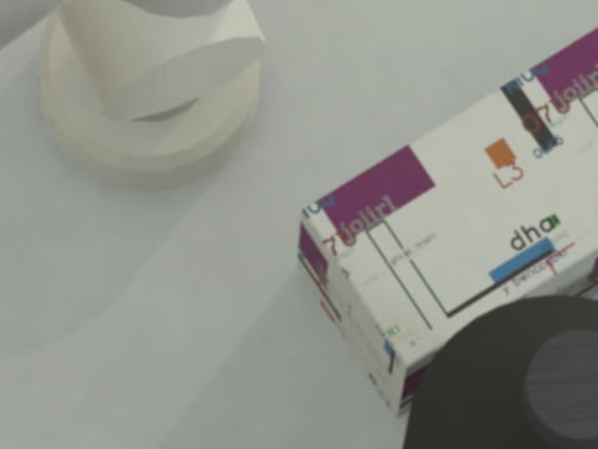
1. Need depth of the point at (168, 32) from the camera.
Close to 1.45 metres.
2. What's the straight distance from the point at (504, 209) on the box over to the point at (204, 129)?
The distance is about 0.11 metres.
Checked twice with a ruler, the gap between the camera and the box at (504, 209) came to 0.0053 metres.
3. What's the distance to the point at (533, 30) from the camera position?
The point at (533, 30) sits about 1.6 metres away.
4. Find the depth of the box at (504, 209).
Roughly 1.5 metres. The 0.0053 metres figure must have the wrong number or unit.
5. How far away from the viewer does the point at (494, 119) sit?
It's 1.51 metres away.
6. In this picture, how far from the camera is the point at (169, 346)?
1.57 metres, roughly.
